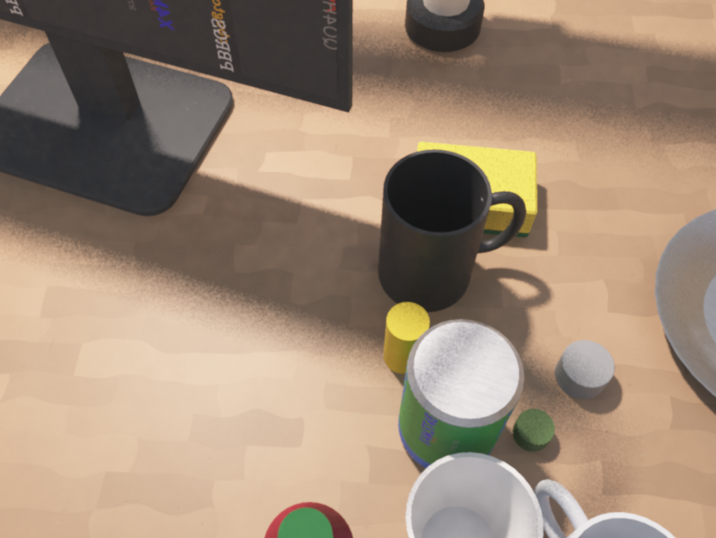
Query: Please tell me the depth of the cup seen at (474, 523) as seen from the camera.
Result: 517 millimetres, roughly.
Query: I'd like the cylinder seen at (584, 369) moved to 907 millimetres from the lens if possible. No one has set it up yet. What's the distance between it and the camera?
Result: Approximately 557 millimetres.
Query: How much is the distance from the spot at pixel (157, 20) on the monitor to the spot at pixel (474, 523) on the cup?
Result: Around 439 millimetres.
